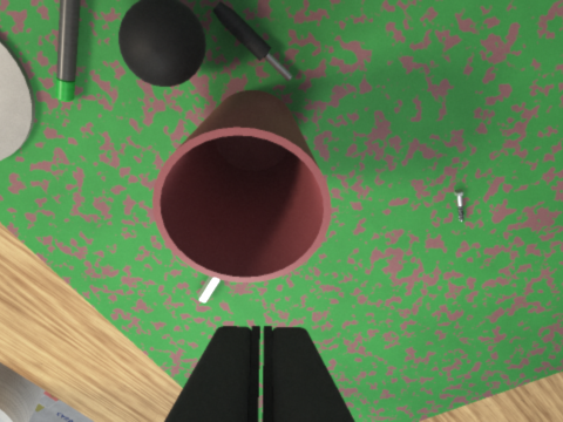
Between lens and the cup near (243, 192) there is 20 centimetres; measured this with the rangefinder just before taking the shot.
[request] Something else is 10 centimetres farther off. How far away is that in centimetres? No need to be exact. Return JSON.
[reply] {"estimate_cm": 30}
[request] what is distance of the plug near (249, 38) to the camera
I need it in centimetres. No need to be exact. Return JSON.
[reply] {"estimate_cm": 18}
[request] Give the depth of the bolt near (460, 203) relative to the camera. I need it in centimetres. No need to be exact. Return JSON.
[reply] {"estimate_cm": 22}
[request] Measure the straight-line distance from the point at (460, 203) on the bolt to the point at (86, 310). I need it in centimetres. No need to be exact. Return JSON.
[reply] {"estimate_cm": 22}
